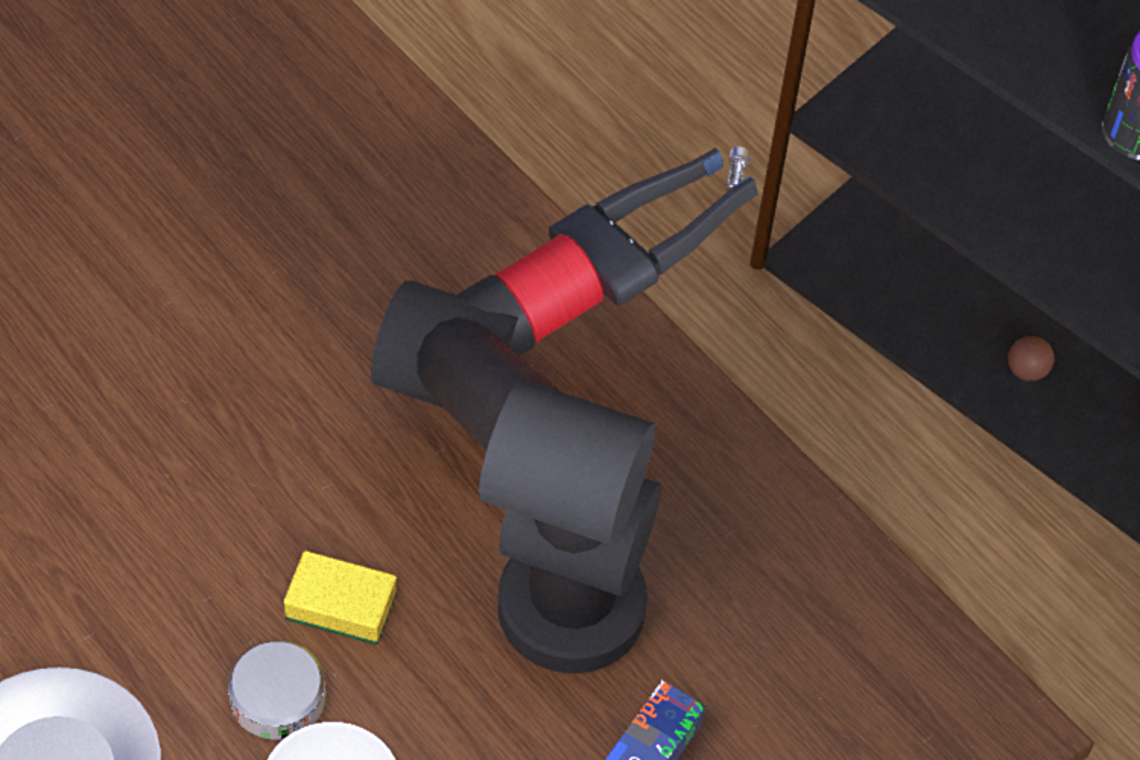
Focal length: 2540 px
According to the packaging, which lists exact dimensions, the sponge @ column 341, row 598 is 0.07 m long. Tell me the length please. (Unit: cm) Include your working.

Actual span ~ 7.0 cm (given)
Answer: 7.0 cm
